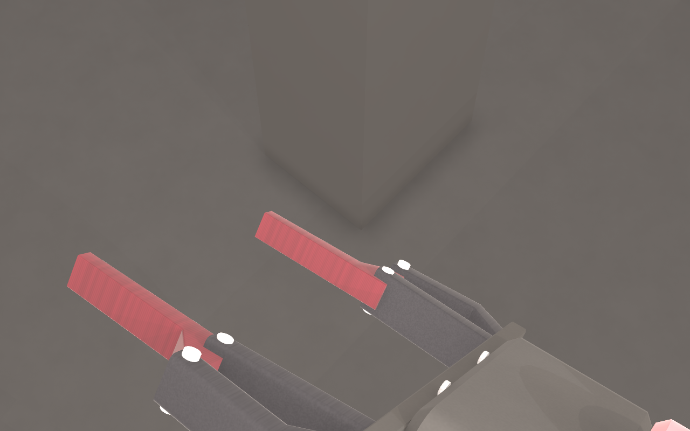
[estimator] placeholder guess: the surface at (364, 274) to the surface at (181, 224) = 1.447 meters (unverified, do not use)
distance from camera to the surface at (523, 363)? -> 0.305 meters
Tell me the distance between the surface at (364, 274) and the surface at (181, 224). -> 1.212 meters
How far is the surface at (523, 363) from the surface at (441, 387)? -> 0.041 meters
